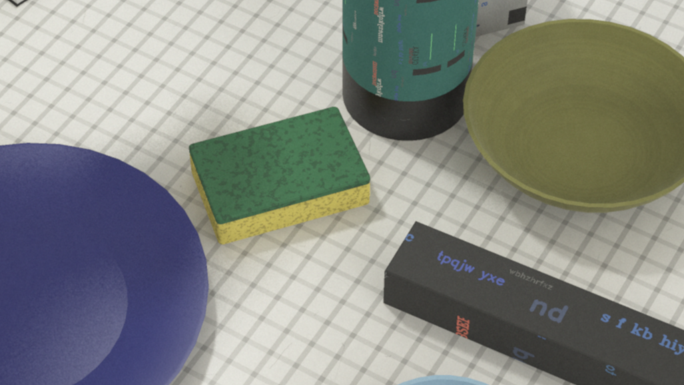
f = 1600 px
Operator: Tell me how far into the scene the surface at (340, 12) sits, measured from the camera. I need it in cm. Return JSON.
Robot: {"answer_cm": 115.2}
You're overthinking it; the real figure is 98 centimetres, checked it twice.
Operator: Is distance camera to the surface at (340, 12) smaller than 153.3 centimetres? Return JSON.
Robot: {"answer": true}
